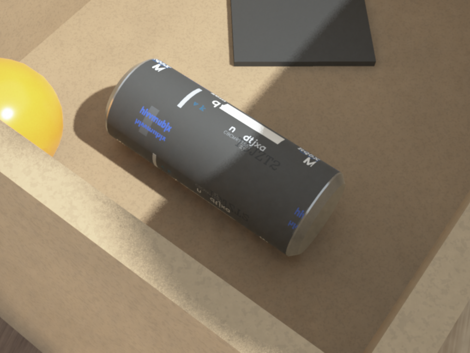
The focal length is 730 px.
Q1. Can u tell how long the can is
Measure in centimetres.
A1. around 13.7 centimeters

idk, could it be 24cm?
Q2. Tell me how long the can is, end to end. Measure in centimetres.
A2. around 13.7 centimeters

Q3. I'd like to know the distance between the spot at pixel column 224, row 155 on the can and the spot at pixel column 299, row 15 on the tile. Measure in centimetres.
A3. around 15.9 centimeters

